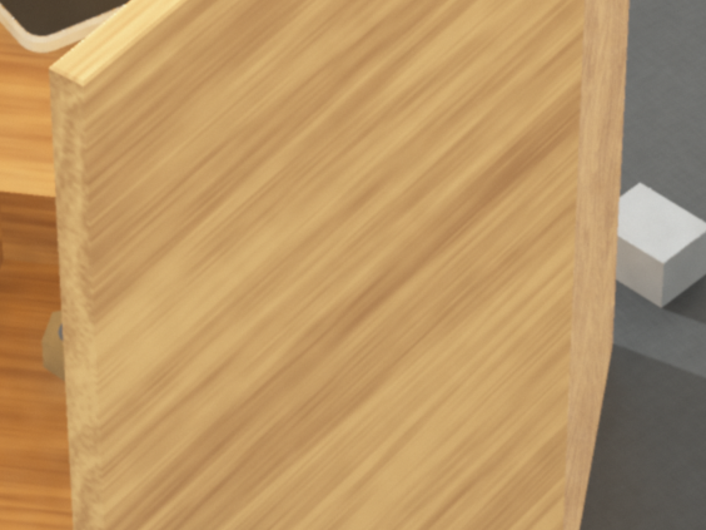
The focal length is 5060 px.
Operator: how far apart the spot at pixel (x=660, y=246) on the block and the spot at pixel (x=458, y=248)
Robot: 47 centimeters
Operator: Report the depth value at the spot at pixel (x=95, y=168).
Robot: 160 centimeters
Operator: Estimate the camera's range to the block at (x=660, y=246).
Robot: 230 centimeters
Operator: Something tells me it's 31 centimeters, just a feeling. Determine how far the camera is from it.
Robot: 230 centimeters
